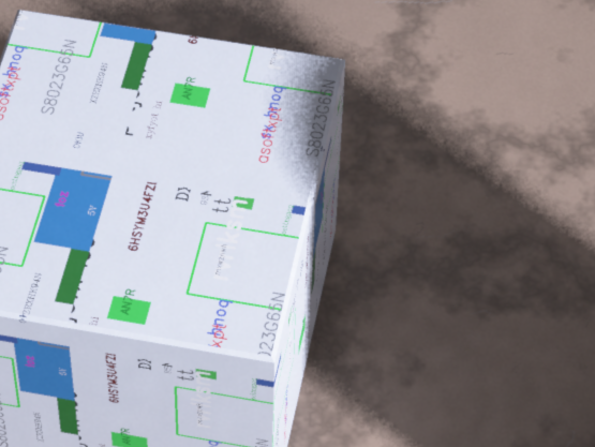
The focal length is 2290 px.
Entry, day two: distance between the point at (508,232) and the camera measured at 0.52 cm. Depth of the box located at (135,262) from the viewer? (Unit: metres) 0.436 meters
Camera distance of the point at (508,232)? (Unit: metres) About 0.517 meters, going by the photo. Is 0.52 cm a typo?
